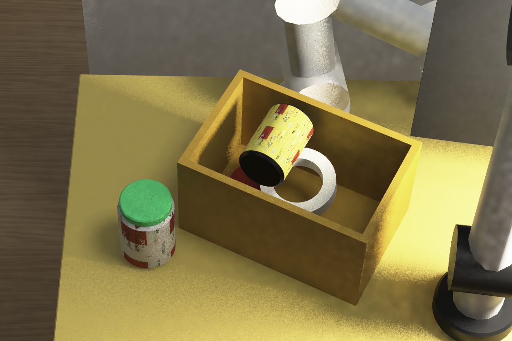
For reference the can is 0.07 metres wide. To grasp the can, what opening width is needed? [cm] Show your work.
Physical size = 7.0 cm (given)
There's nothing to calculate: the width is 7.0 cm.
